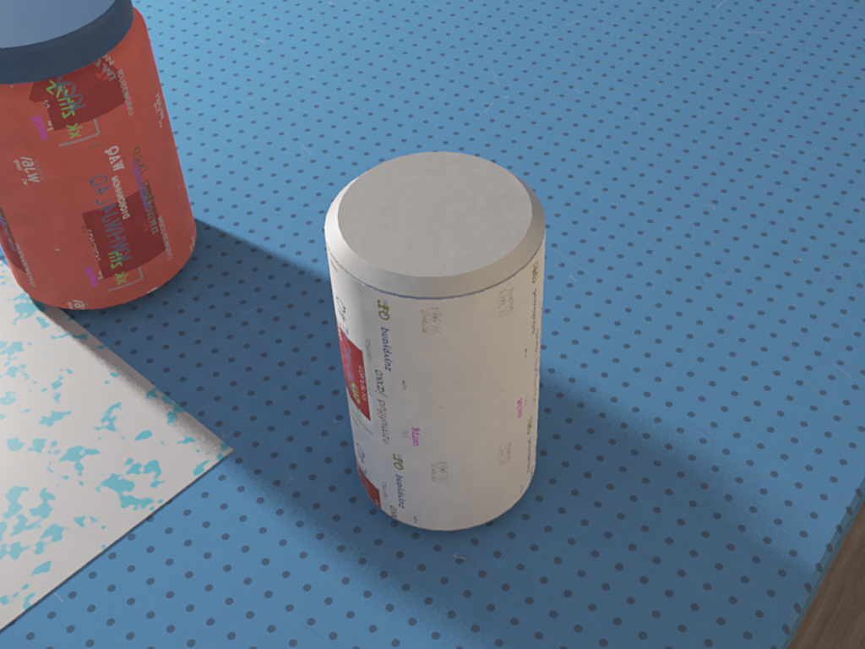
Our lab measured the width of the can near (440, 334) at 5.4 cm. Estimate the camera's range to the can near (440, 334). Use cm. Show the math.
Physical span ≈ 5.4 cm (given)
Edge pixels: (340, 341), (540, 341)
Span in pixels = 540 − 340 = 200 px
Focal length ≈ 1130 px
Distance = focal length × physical span ÷ span in pixels = 1130 × 5.4 ÷ 200 = 30.5 cm
